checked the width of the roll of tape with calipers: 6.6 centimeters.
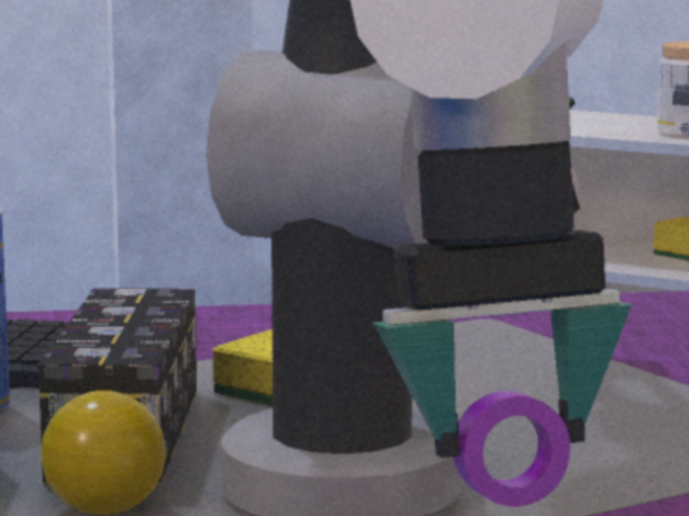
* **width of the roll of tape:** 6.6 centimeters
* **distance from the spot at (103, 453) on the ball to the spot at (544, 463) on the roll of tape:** 34.5 centimeters
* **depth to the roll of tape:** 111.3 centimeters
